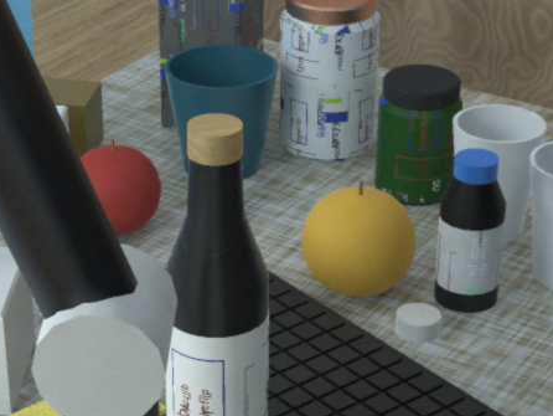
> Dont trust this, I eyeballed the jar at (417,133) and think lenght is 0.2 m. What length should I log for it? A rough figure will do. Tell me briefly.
Estimated 0.1 m.
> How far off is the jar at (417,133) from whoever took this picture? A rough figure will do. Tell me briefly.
Maybe 1.3 m.
